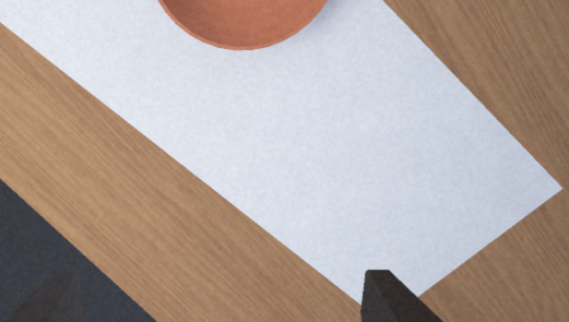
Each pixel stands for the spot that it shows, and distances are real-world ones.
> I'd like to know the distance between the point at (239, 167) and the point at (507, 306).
32.2 centimeters
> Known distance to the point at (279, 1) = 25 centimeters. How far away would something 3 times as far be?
75 centimeters
